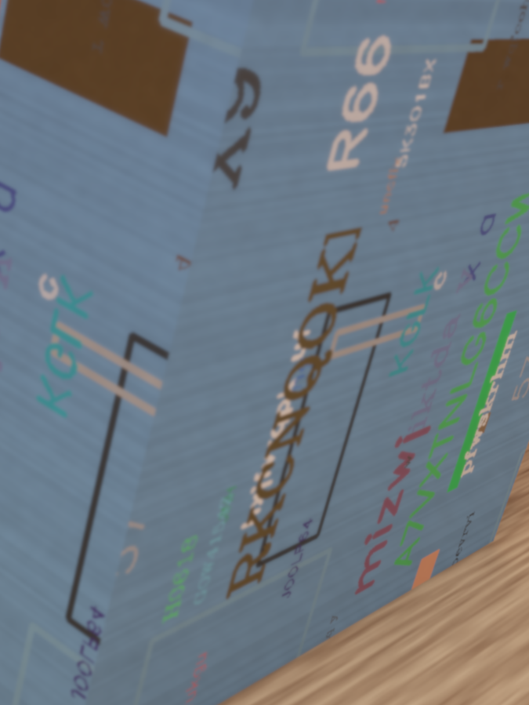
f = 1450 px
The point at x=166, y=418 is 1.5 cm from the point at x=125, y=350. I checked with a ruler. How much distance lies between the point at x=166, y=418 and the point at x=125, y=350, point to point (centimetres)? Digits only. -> 1.5
